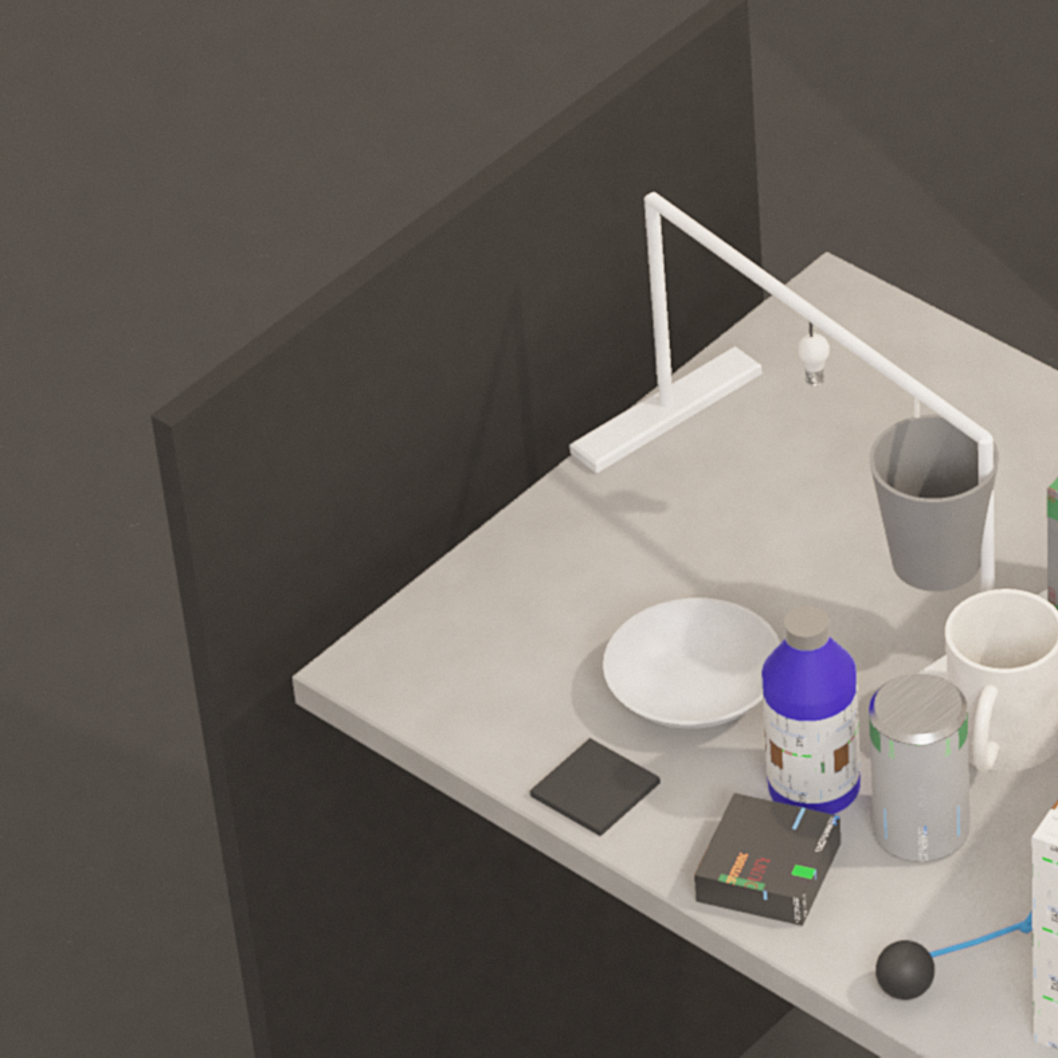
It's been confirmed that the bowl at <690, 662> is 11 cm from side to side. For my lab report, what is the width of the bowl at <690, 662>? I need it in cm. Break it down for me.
True size ≈ 11.0 cm (given)
Answer: 11.0 cm
